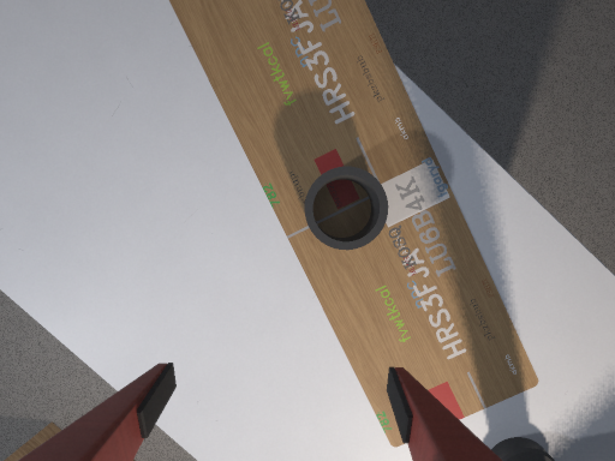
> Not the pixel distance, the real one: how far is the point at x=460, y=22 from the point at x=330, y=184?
I'd say 119.5 centimeters.
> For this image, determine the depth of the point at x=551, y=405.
It's roughly 38.3 centimeters from the lens.
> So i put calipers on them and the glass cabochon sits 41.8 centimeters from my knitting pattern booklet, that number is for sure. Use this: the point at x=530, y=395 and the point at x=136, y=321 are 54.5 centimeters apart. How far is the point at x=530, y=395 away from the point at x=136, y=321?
You said it's 54.5 centimeters.
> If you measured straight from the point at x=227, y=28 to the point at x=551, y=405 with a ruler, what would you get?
I get 65.5 centimeters.
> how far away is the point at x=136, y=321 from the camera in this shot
38.6 centimeters.
